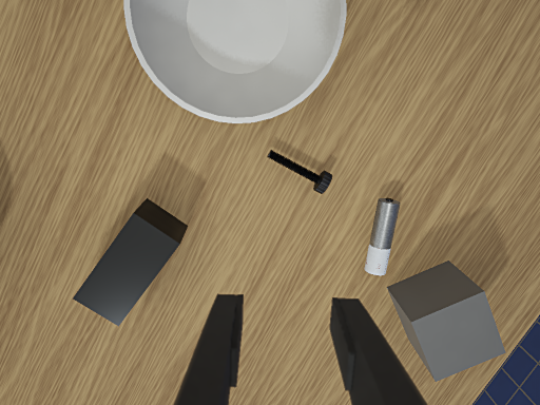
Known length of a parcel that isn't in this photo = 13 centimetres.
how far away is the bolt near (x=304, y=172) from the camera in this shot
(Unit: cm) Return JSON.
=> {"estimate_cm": 27}
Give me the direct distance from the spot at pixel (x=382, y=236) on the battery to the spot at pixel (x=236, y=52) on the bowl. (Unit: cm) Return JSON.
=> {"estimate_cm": 15}
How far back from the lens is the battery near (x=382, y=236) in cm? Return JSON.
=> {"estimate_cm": 28}
